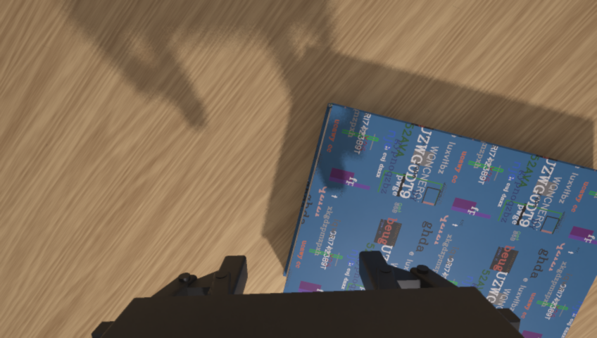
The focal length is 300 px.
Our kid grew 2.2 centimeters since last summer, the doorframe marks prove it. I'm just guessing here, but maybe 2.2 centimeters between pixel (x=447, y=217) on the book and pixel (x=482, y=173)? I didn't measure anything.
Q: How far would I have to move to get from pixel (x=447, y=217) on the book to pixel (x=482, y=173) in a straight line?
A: 3 centimeters
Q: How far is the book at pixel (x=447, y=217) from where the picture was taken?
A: 16.4 centimeters
